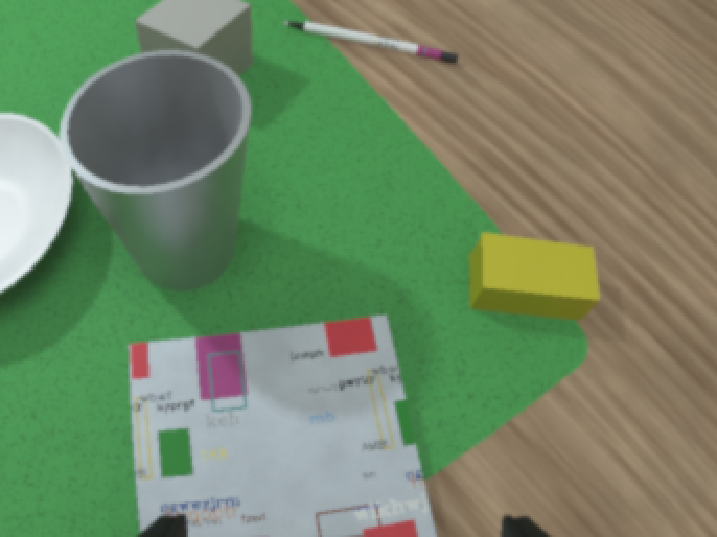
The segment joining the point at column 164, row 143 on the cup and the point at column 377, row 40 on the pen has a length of 0.18 m.
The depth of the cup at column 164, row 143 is 0.27 m.
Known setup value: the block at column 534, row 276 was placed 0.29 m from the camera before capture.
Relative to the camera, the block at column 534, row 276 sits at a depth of 0.29 m.
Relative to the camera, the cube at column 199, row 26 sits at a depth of 0.32 m.
